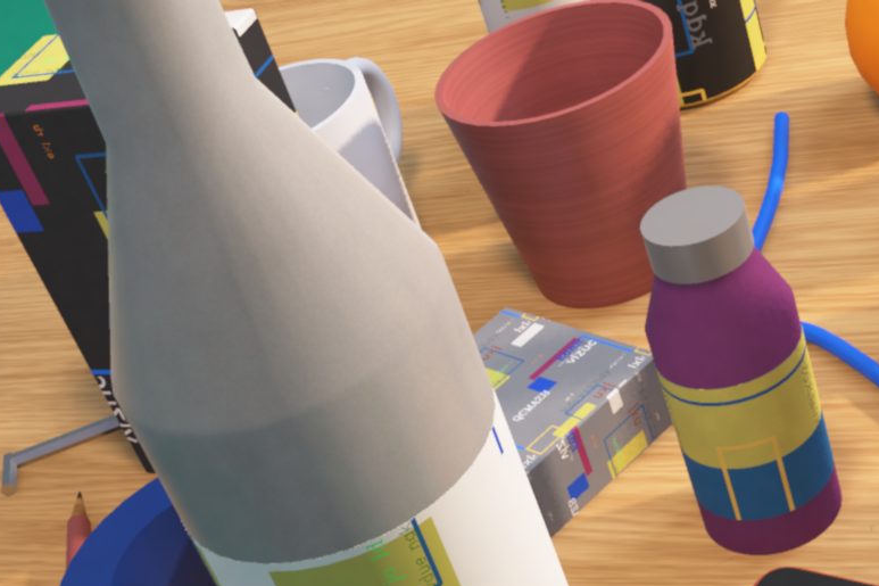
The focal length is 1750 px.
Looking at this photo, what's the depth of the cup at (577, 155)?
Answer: About 625 mm.
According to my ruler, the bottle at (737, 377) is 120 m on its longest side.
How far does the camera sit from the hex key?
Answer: About 721 mm.
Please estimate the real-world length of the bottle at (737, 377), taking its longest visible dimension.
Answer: Roughly 118 mm. The 120 m figure must have the wrong number or unit.
